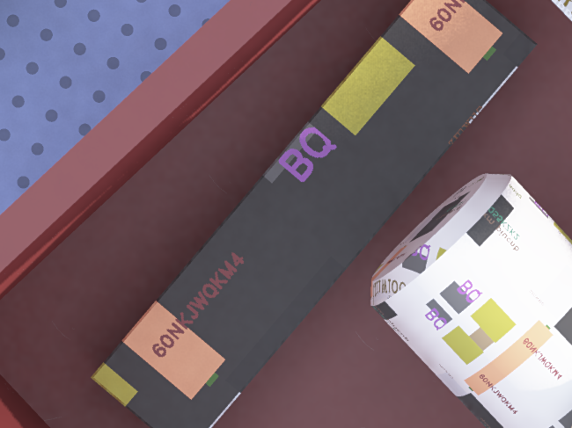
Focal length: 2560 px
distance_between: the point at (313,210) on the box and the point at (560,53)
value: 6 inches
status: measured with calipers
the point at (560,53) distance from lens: 49.4 inches
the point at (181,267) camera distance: 49.6 inches
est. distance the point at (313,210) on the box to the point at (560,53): 6 inches
